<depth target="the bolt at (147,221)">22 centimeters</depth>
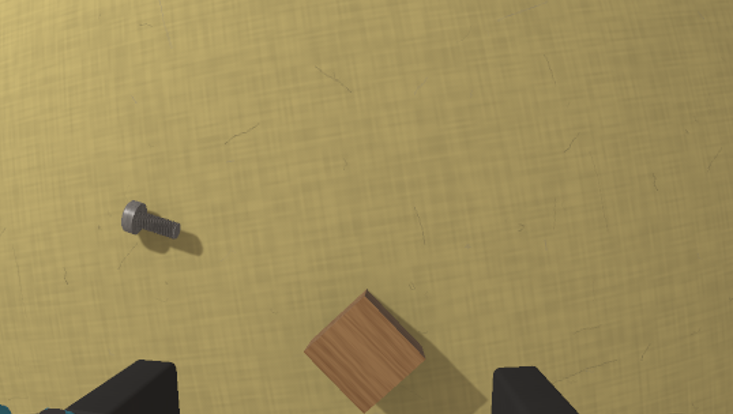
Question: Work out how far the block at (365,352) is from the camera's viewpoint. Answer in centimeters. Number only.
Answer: 20.2

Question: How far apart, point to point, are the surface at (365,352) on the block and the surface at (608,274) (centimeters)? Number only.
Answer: 10.4

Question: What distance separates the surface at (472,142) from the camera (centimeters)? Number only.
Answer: 22.7

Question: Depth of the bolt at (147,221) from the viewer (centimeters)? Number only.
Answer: 22

